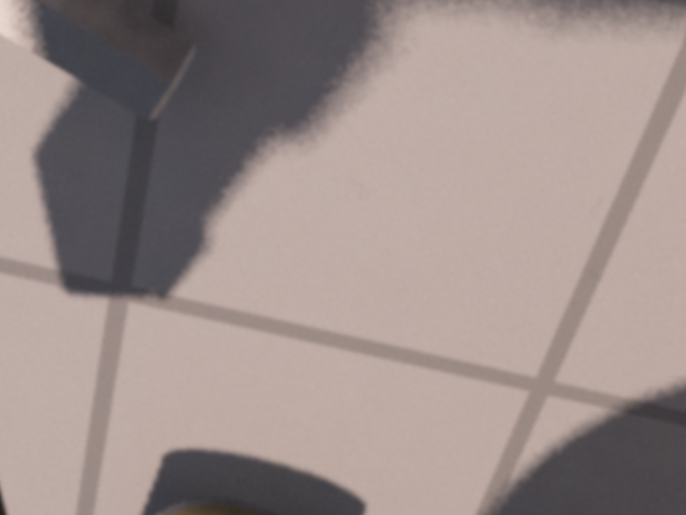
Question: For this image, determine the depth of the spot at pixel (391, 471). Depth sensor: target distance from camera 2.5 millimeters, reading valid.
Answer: That 2.5 millimeters doesn't fit this picture. I'd estimate 139 millimeters.

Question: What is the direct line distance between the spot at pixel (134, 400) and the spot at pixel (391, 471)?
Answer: approximately 32 millimeters

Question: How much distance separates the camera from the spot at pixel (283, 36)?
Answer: approximately 107 millimeters

